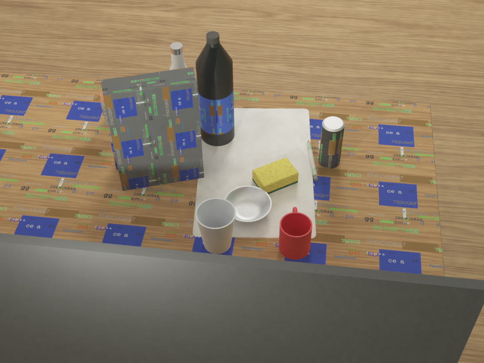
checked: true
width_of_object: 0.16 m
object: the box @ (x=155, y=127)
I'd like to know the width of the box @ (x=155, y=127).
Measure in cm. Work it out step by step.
Physical span: about 16.0 cm (as stated)
There's nothing to calculate: the width is 16.0 cm.
